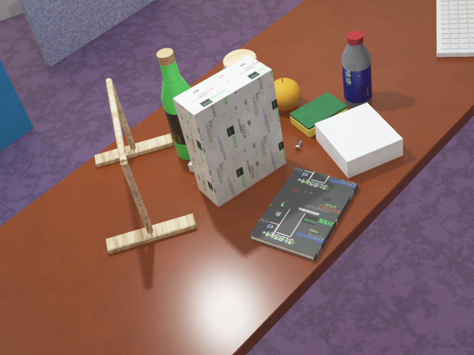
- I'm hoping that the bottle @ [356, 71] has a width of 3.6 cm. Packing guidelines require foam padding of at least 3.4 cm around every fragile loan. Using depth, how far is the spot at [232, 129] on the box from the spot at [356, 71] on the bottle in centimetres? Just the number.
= 30.3
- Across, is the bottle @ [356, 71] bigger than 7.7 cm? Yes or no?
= no
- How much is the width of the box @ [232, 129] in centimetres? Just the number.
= 17.2
